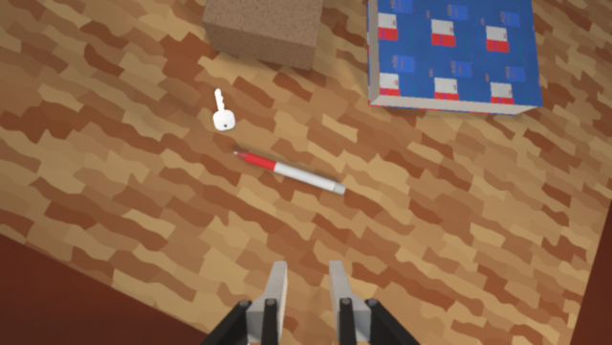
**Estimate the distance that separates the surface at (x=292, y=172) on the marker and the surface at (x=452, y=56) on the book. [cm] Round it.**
24

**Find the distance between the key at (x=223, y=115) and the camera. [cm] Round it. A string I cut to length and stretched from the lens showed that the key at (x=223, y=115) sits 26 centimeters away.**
26

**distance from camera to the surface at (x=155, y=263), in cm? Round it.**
24

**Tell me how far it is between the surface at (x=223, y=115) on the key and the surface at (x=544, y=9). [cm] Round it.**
47

